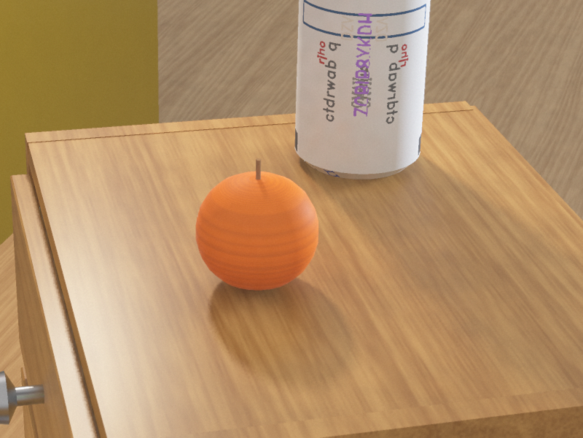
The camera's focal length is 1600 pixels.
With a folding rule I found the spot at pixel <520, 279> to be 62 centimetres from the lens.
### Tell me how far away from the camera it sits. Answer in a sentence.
No need to estimate: it's 62 centimetres.

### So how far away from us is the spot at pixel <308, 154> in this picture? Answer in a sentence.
That's 70.2 centimetres.

